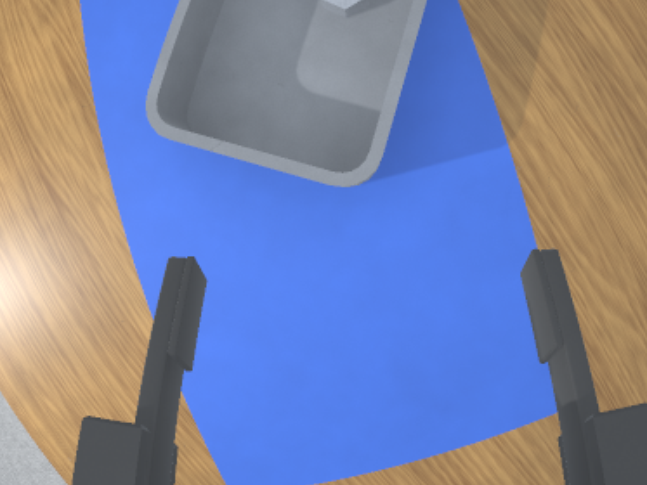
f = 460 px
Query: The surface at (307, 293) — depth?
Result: Relative to the camera, the surface at (307, 293) sits at a depth of 256 mm.
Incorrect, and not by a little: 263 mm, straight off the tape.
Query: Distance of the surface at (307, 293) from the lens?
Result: Seen from the camera, the surface at (307, 293) lies at a depth of 263 mm.
